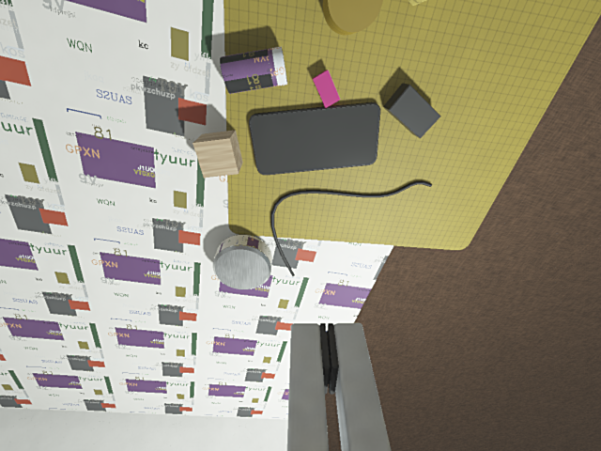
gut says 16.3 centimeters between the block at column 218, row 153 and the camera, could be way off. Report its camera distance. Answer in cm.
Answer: About 28.6 centimeters.
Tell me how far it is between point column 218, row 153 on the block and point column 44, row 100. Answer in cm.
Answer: About 19.6 centimeters.
